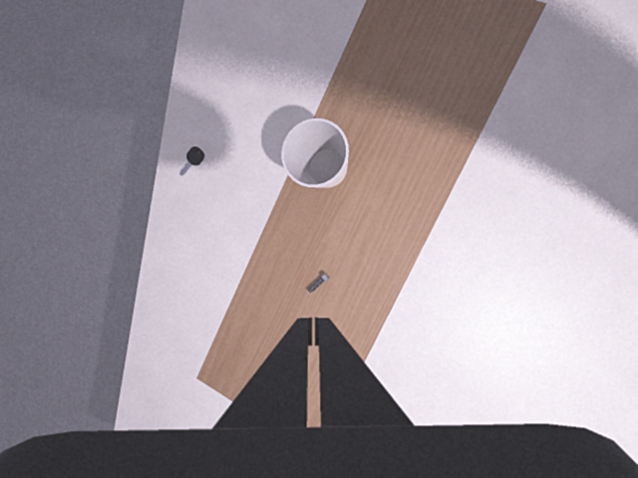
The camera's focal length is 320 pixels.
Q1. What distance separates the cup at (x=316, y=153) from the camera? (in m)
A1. 0.461

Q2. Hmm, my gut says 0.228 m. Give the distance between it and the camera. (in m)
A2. 0.461

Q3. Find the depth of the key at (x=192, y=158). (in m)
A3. 0.505

